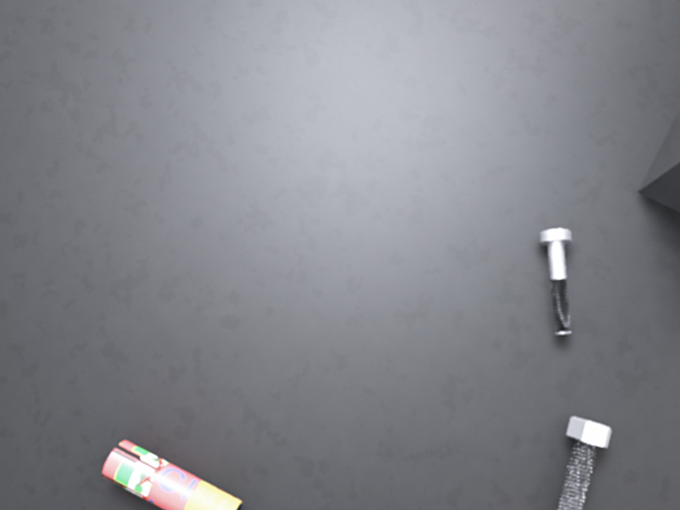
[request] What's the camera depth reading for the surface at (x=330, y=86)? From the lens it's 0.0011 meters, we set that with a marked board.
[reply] 0.0011 meters can't be right. It looks like about 0.245 meters.
